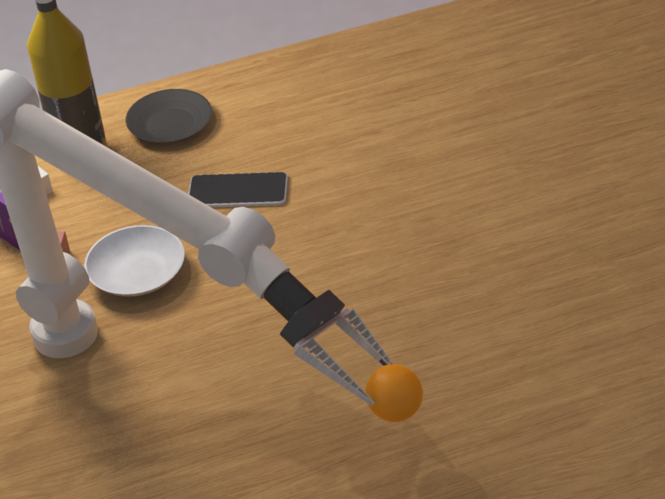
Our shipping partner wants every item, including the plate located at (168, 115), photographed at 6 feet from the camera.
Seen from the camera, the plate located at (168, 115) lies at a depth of 9 feet.
